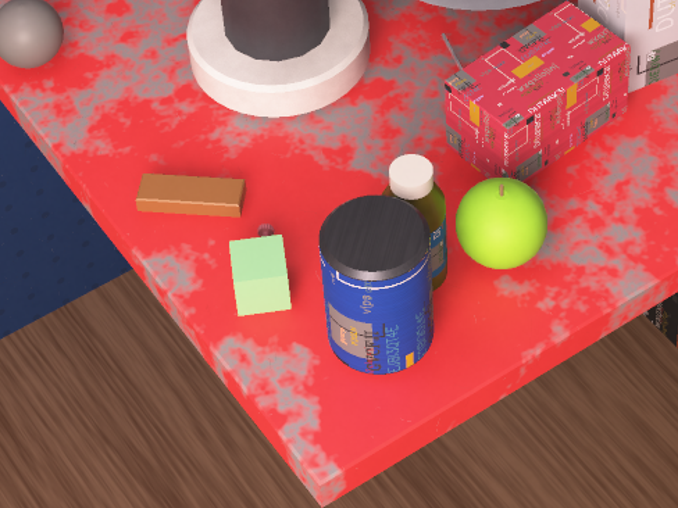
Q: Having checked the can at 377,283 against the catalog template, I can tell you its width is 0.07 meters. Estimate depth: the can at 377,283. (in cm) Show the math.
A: Physical span = 7.0 cm, as given
Edges: (323, 287), (432, 281)
Span in the image = √((432 − 323)² + (287 − 281)²) = 109 px
Focal length ≈ 2070 px
Distance = focal length × physical span ÷ span in the image = 2070 × 7.0 ÷ 109 = 132.9 cm
